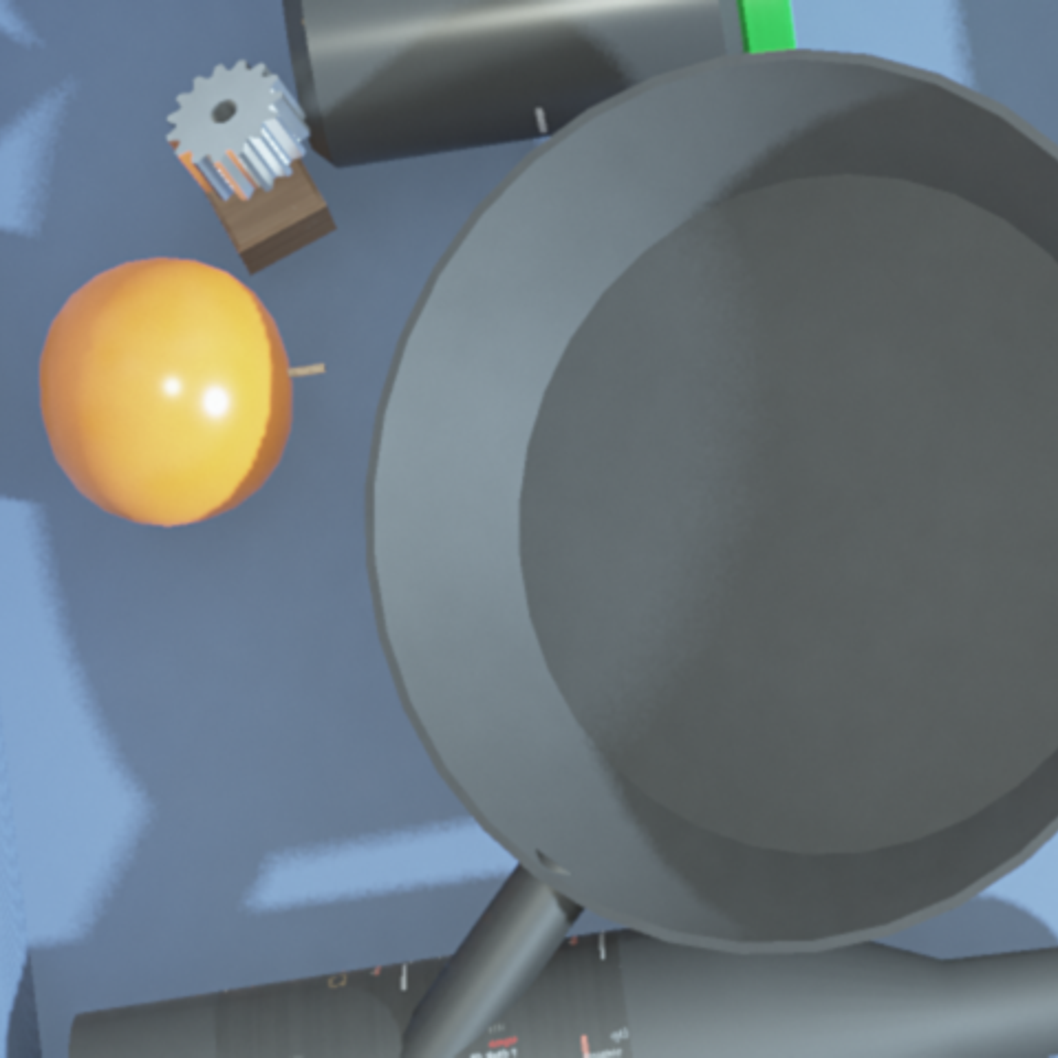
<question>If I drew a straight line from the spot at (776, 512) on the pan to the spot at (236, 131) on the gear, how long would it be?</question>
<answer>Taking depth into account, the spot at (776, 512) on the pan and the spot at (236, 131) on the gear are 7.3 inches apart.</answer>
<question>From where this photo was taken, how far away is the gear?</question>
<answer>The distance between the lens and the gear is 47.8 inches.</answer>
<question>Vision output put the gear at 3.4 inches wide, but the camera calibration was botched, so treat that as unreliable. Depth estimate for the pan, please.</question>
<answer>In camera coordinates, the pan has a depth of 46.9 inches.</answer>
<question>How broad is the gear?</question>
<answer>The true width of the gear is 1.4 inches.</answer>
